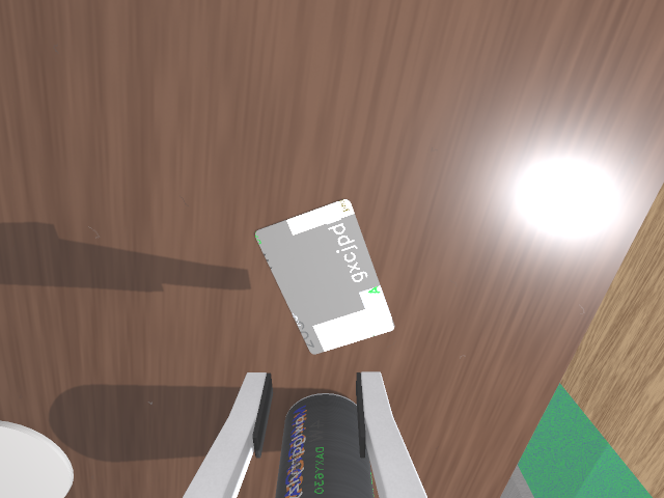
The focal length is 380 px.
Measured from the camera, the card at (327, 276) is 210 mm away.
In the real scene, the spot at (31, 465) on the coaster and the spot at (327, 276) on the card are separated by 249 mm, point to point.
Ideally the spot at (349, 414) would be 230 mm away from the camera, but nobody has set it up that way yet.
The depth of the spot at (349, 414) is 228 mm.
